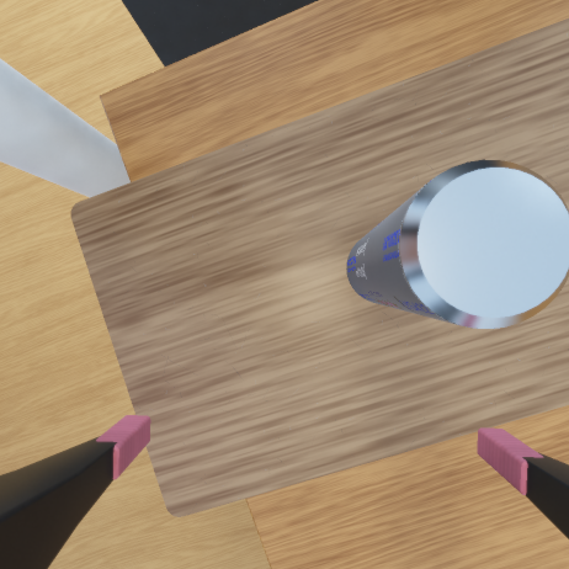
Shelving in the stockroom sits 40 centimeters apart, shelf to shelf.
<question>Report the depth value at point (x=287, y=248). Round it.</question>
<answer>It's roughly 23 centimeters from the lens.</answer>
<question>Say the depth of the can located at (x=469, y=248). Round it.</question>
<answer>Maybe 9 centimeters.</answer>
